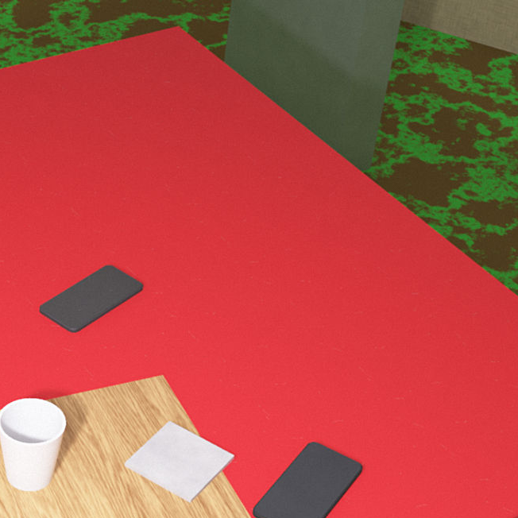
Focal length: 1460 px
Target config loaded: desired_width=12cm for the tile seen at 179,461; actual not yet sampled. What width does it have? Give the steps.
Distance from the camera: about 177.2 cm
Endpoints: (147, 442), (213, 479)
Apparent size = sqrt((213 - 147)^2 + (479 - 442)^2) = 76 px
Actual size = distance from the camera * apparent size / focal length = 177.2 * 76 / 1460 = 9.2 cm
